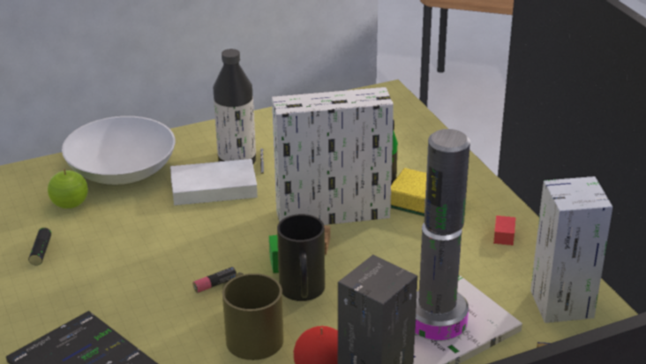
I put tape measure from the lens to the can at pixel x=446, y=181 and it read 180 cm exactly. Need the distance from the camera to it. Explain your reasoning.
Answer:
Depth = 180.0 cm (your figure)
Answer: 180.0 cm
